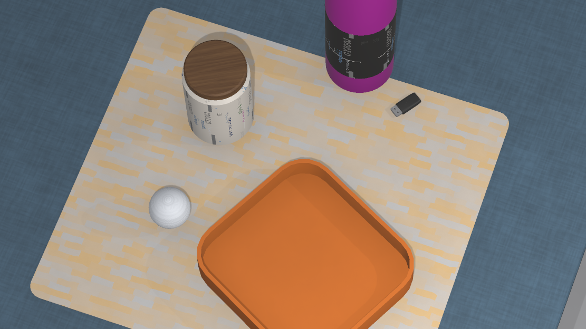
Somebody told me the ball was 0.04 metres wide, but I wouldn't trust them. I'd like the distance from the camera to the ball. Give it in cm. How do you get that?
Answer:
True size ≈ 5.0 cm
Opposite edges: (149, 207), (190, 207)
Size in the image = 190 − 149 = 41 px
Focal length ≈ 2060 px
Distance from the camera = focal length × true size / size in the image = 2060 × 5.0 / 41 = 251.2 cm
